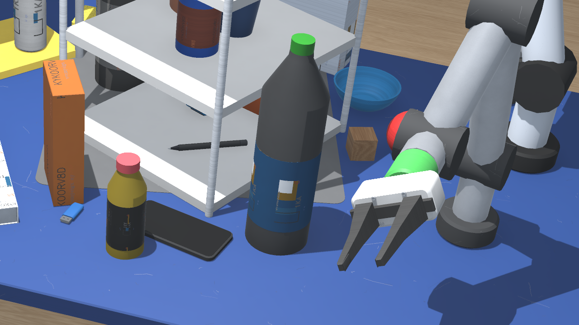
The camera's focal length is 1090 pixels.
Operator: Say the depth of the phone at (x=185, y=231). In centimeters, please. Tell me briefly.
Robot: About 149 cm.
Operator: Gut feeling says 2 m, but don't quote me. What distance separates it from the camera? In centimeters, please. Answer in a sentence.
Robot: The camera is 149 cm from the phone at (x=185, y=231).
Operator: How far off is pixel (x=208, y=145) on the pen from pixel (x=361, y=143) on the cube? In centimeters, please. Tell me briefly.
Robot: Around 24 cm, point to point.
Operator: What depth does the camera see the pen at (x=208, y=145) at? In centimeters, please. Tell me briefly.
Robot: 165 cm from the camera.
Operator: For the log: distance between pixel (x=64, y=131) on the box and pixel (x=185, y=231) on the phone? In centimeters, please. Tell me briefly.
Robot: Somewhere around 21 cm.
